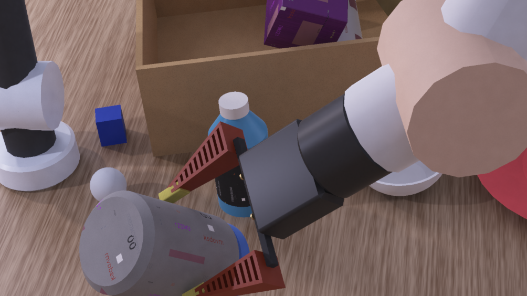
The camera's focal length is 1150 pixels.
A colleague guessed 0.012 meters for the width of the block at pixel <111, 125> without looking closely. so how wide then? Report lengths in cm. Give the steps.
Depth: about 132.7 cm
Opposite edges: (97, 127), (124, 123)
Size in pixels = sqrt((124 - 97)^2 + (127 - 123)^2) = 27 px
Actual size = depth * size in pixels / focal length = 132.7 * 27 / 1150 = 3.1 cm
